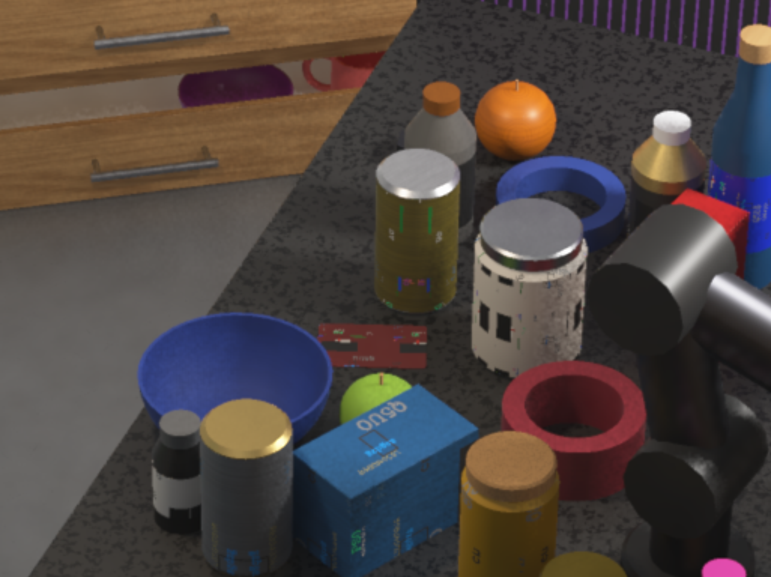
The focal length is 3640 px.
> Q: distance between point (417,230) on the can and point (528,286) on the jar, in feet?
0.4 feet.
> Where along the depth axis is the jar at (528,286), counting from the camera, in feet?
9.2 feet.
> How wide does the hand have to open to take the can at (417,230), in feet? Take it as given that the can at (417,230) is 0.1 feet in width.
0.1 feet.
